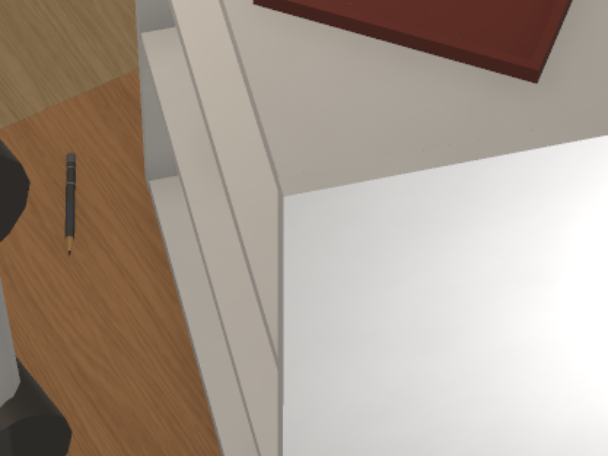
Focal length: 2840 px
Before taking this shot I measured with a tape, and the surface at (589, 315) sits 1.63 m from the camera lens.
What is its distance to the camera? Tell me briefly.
The camera is 1.63 m from the surface at (589, 315).

